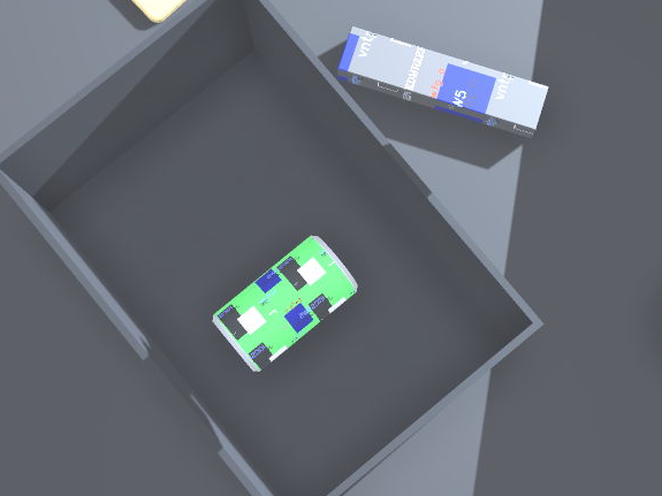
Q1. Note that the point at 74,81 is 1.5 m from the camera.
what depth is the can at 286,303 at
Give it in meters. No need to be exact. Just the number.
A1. 1.4

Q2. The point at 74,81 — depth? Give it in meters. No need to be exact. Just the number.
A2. 1.5

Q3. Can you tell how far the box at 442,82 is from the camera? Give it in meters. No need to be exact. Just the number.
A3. 1.5

